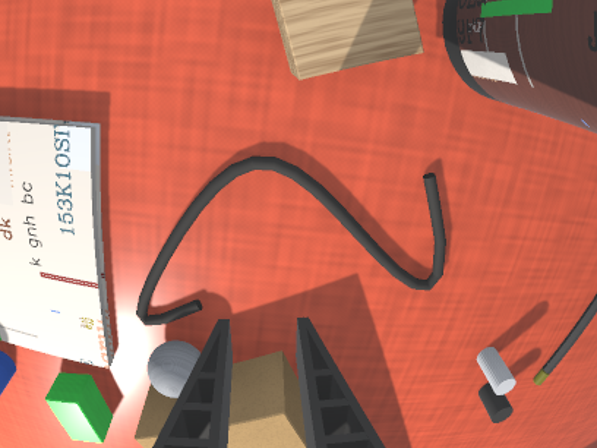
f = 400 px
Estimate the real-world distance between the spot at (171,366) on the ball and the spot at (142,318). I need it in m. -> 0.032
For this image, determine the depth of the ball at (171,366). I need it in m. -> 0.192
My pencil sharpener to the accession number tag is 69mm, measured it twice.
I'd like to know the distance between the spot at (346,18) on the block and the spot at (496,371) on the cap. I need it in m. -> 0.224
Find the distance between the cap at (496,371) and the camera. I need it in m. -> 0.223
